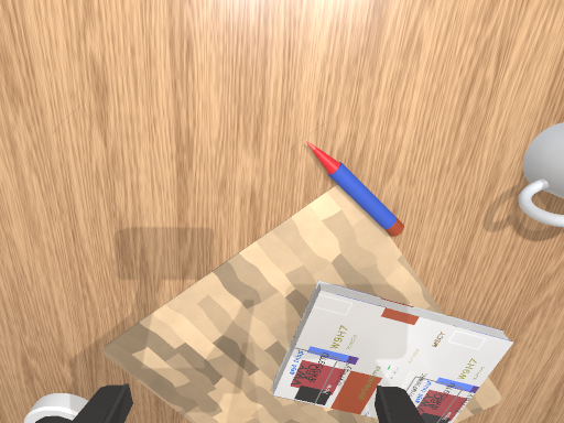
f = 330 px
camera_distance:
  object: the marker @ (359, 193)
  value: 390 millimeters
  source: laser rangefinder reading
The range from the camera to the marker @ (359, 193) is 390 millimeters.
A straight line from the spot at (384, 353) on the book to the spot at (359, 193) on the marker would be 254 millimeters long.
